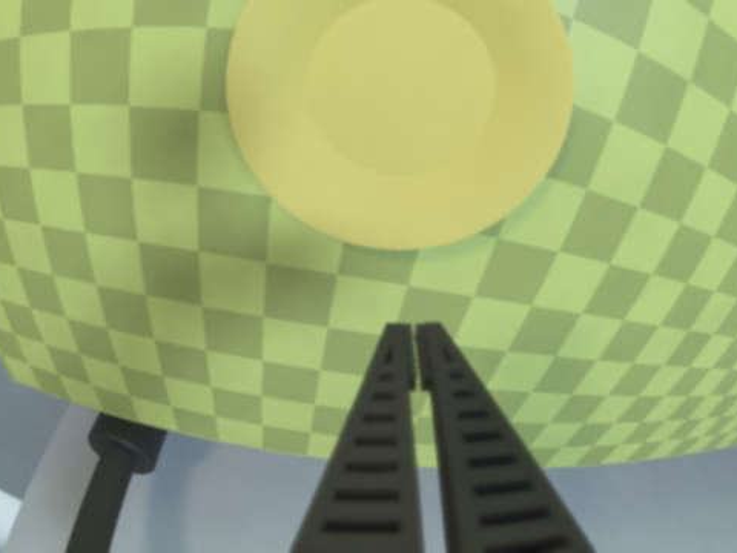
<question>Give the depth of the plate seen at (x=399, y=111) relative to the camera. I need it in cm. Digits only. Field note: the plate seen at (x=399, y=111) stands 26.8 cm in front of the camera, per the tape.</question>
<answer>26.8</answer>
